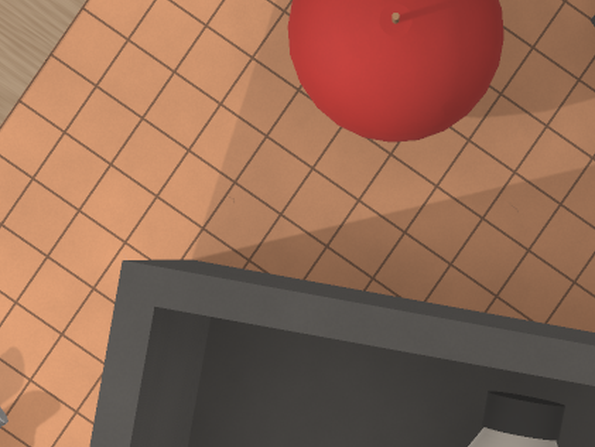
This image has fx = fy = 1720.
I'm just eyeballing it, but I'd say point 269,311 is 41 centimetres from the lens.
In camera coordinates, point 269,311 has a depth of 50.9 centimetres.
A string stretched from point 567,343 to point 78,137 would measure 25.5 centimetres.
